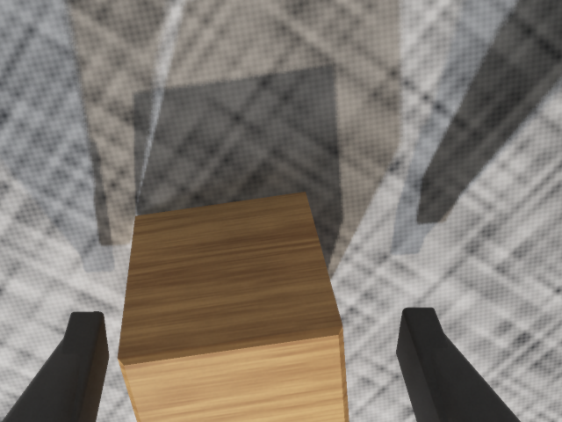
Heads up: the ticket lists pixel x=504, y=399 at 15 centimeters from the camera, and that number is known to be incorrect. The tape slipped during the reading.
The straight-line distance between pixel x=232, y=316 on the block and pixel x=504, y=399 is 10.8 centimeters.
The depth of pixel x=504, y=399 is 19.2 centimeters.
